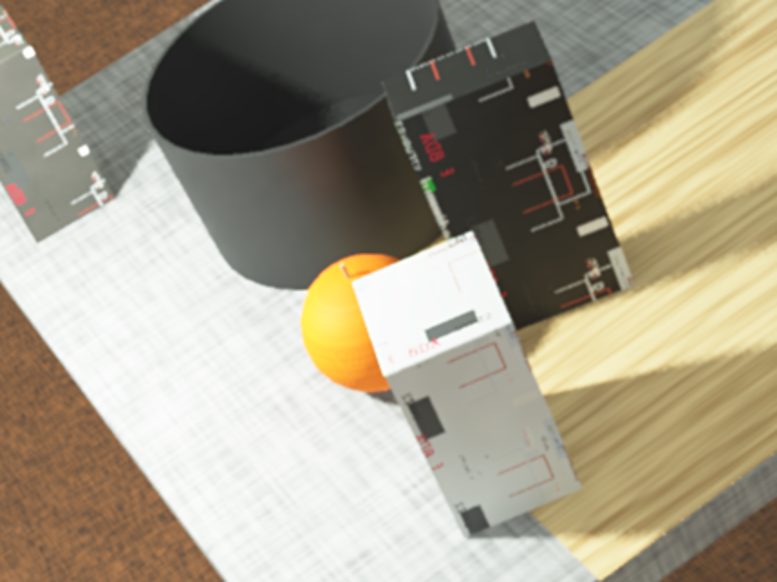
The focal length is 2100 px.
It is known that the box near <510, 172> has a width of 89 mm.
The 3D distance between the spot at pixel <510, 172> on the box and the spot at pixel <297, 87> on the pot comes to 323 mm.
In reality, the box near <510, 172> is 89 mm wide.
